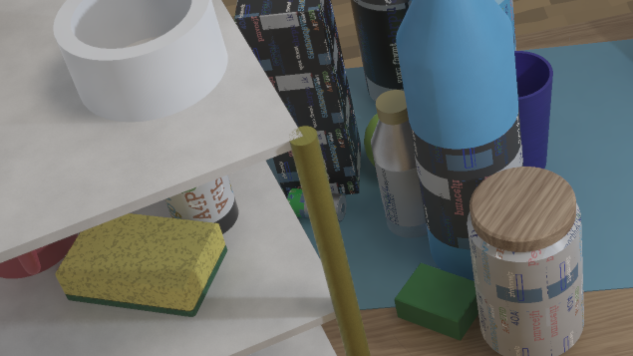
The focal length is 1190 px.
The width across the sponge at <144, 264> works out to 7 centimetres.
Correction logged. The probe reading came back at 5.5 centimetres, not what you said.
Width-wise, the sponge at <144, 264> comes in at 5.5 centimetres.
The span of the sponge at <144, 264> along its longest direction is 8.3 centimetres.
